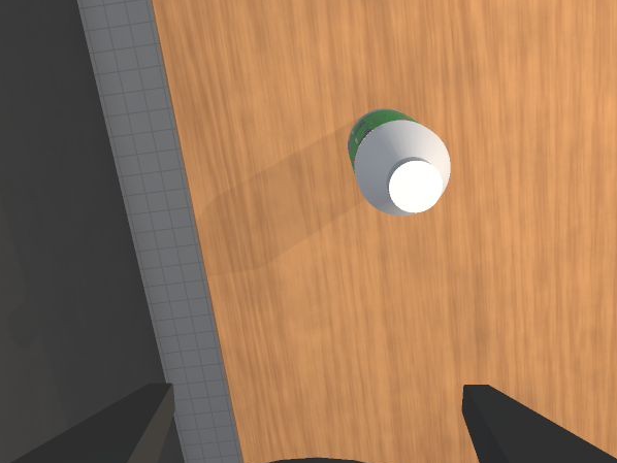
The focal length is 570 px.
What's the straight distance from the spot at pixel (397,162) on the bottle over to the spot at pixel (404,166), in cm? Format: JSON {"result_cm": 1.2}
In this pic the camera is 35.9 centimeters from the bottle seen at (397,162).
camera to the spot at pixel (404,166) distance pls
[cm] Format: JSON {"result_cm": 34.7}
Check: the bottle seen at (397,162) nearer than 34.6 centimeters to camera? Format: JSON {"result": false}
